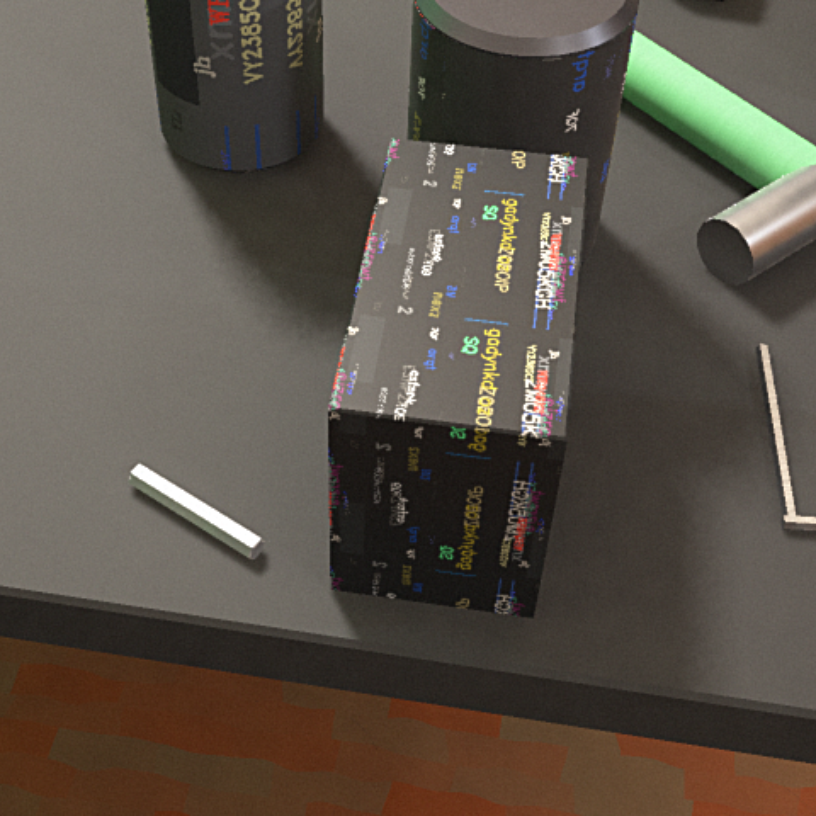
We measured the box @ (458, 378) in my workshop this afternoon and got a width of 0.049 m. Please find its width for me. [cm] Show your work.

Actual size = 4.9 cm (given)
No estimate is needed, so the answer is 4.9 cm.
